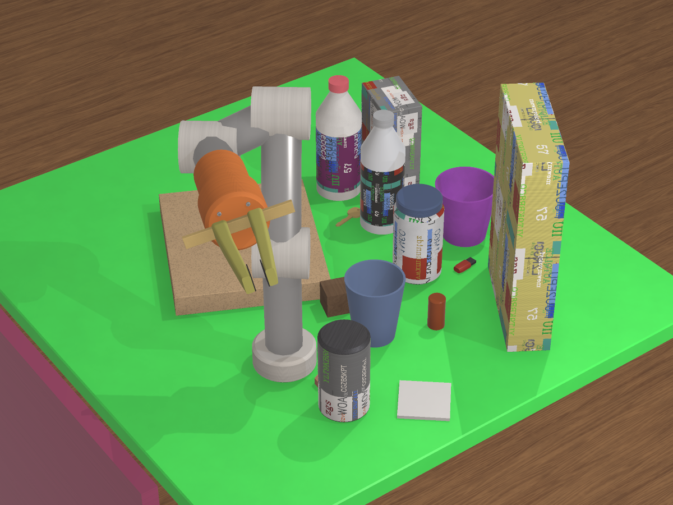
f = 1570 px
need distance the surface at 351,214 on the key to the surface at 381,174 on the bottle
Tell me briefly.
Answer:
Close to 0.12 metres.
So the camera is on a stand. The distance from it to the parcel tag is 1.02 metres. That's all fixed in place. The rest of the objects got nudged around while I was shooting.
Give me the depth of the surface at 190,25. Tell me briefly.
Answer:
The camera is 4.71 metres from the surface at 190,25.
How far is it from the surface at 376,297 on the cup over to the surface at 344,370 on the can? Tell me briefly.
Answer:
Approximately 0.14 metres.
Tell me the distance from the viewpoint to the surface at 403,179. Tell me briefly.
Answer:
I'd estimate 2.28 metres.
